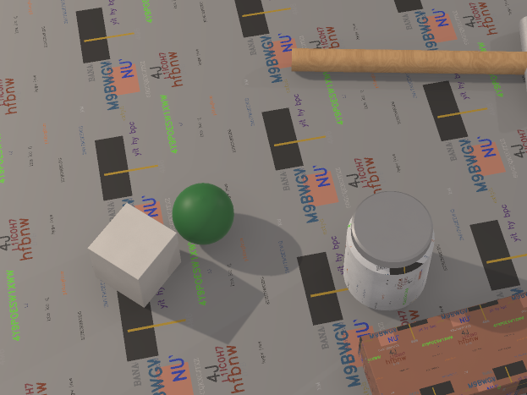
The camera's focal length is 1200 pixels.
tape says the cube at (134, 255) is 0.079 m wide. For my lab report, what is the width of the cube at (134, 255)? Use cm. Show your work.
True span ~ 7.9 cm, as given
There's nothing to calculate: the width is 7.9 cm.
